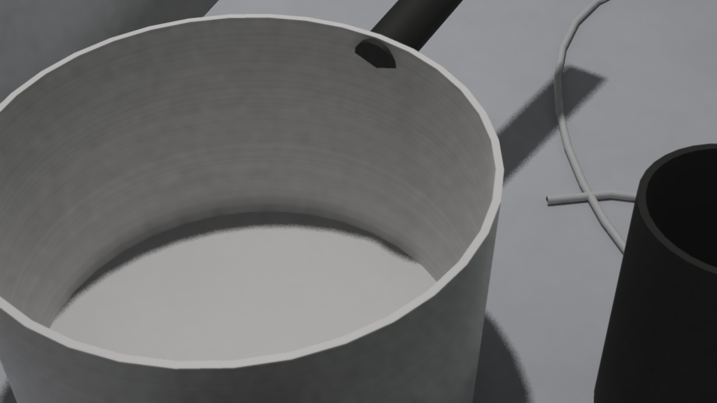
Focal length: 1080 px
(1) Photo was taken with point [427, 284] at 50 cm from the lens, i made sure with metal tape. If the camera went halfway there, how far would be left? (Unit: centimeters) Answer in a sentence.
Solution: It works out to 25 cm.
